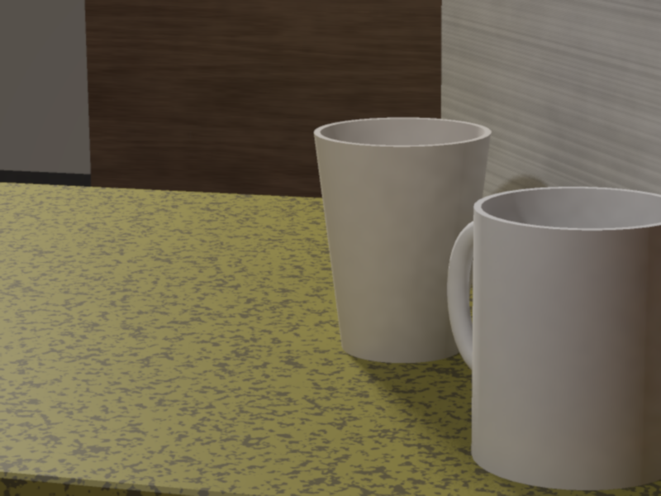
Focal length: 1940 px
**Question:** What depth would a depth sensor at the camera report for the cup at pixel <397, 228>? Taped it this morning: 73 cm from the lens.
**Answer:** 73 cm

